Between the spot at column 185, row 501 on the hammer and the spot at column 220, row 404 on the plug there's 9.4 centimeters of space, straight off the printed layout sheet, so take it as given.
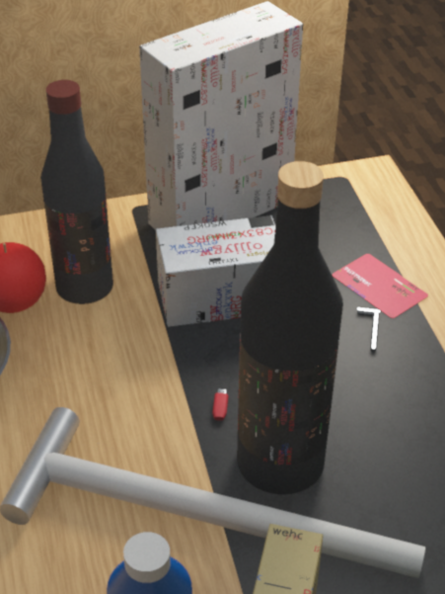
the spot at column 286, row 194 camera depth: 53.5 centimeters
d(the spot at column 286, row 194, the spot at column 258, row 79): 28 centimeters
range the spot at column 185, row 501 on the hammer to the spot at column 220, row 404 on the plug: 9.4 centimeters
